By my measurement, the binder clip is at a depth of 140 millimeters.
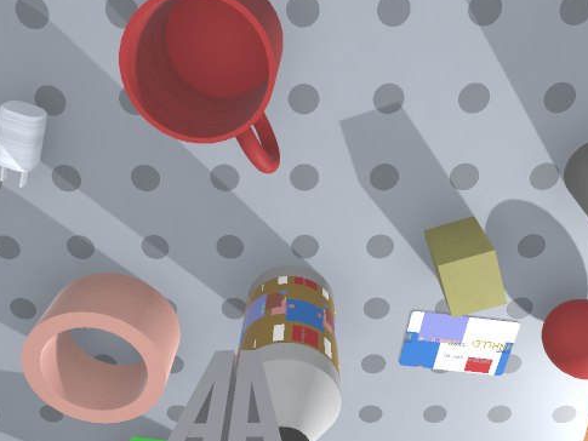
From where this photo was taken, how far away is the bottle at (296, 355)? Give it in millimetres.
I'd say 323 millimeters.
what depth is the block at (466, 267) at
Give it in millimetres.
That's 351 millimeters.
